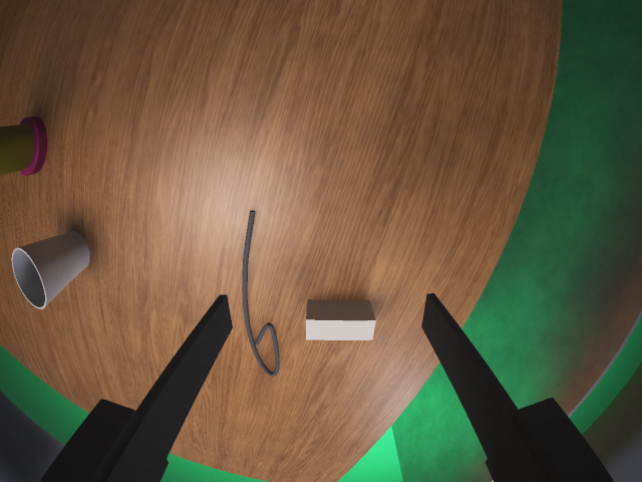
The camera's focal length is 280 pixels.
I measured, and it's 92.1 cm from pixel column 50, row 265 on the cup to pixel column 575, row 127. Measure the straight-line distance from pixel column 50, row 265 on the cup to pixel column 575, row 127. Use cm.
92.1 cm
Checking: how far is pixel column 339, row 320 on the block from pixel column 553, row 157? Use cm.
I get 59.4 cm.
